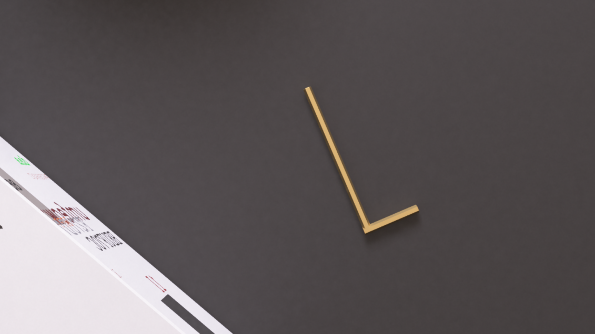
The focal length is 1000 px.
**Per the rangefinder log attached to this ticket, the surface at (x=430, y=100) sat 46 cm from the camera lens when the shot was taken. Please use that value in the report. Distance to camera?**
46 cm

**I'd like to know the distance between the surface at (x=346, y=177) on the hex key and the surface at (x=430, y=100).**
5.2 cm

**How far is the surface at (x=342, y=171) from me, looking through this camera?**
45.5 cm

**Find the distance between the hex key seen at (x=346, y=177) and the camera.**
45.5 cm

